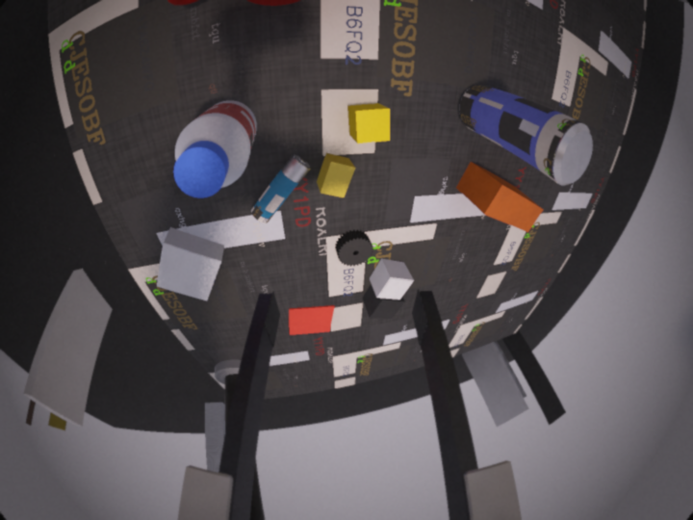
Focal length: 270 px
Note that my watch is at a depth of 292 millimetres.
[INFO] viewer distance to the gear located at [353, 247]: 302 millimetres.
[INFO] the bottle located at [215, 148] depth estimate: 121 millimetres.
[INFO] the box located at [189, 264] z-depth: 247 millimetres.
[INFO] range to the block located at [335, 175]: 229 millimetres.
